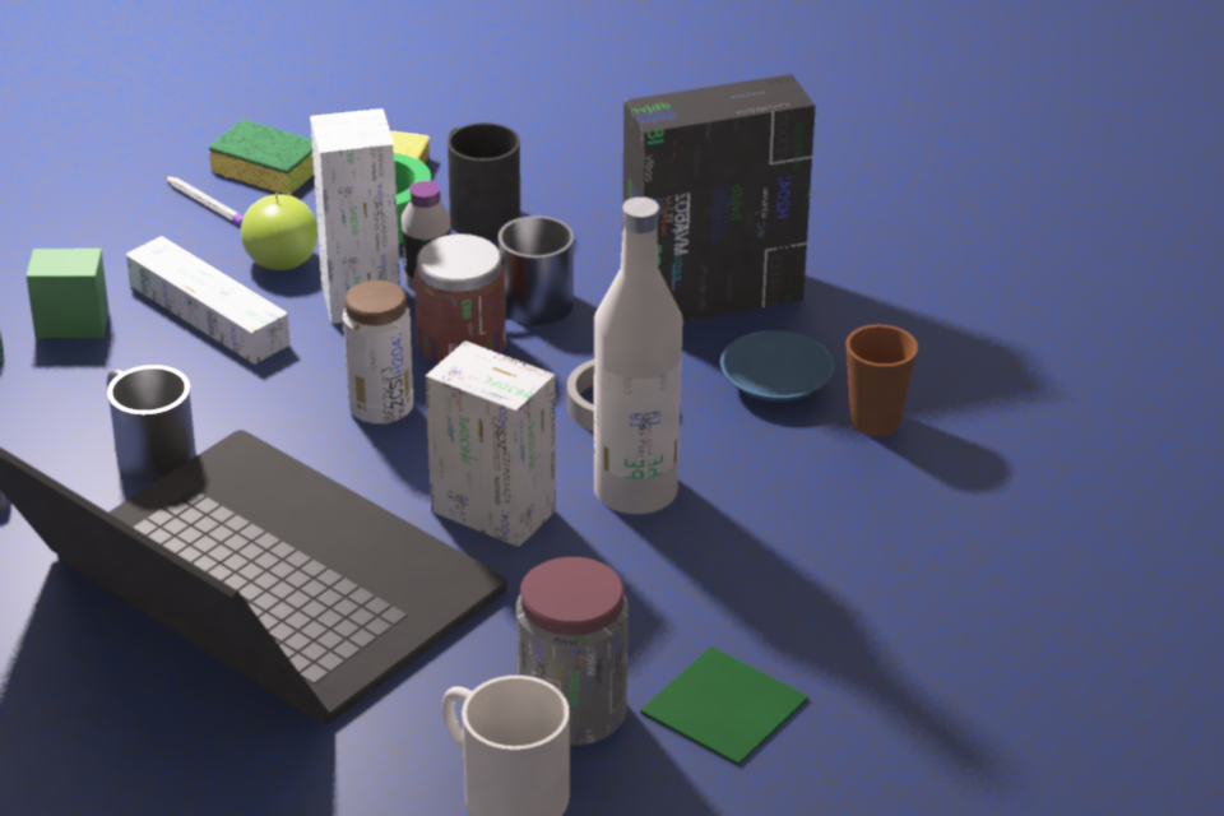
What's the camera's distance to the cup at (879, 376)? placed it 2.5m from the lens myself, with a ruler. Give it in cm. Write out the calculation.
Distance ≈ 250.0 cm (from the question)
No estimate is needed, so the answer is 250.0 cm.
